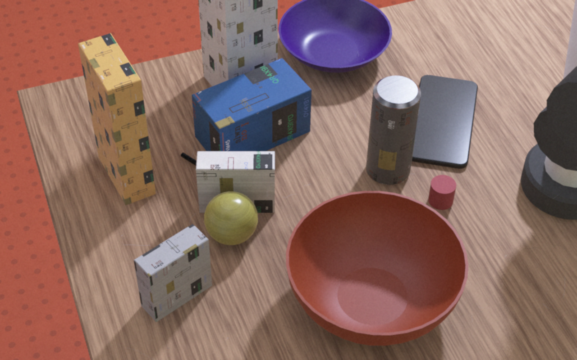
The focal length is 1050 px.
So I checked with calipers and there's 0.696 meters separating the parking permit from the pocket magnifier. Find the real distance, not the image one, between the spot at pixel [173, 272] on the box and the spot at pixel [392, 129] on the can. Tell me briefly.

~0.294 meters

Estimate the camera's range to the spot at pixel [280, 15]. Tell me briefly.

The depth is 2.691 meters.

